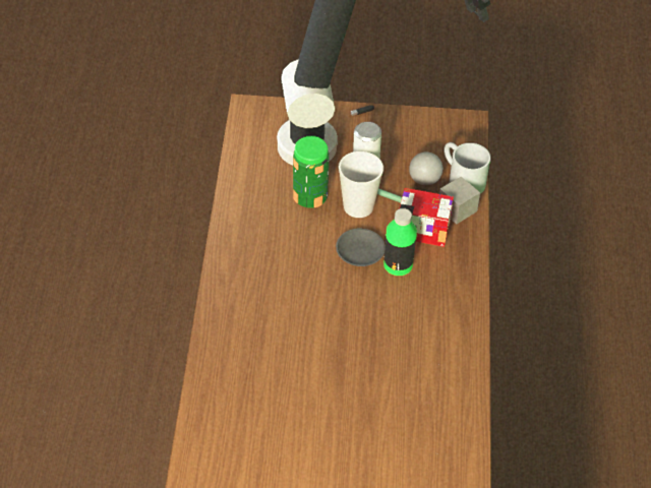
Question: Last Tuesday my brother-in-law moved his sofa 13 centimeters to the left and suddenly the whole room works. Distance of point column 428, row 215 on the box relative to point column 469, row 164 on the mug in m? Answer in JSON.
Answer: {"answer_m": 0.22}

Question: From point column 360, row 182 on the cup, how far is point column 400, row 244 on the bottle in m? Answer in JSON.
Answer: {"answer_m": 0.22}

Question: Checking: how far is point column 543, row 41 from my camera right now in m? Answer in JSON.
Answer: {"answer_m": 4.08}

